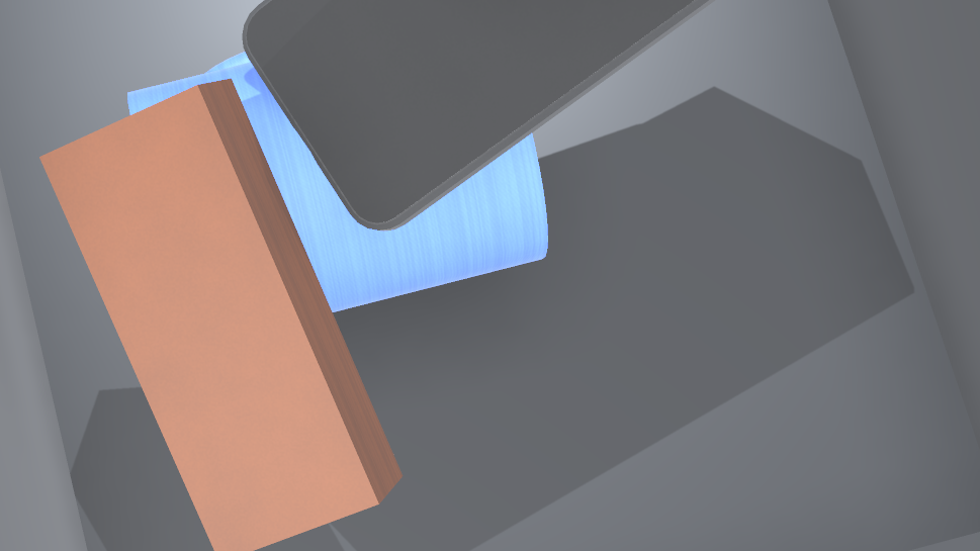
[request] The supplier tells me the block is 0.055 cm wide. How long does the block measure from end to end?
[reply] 0.121 m
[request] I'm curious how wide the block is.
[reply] I think there's been a mix-up: it looks like 0.055 m, not 0.055 cm.
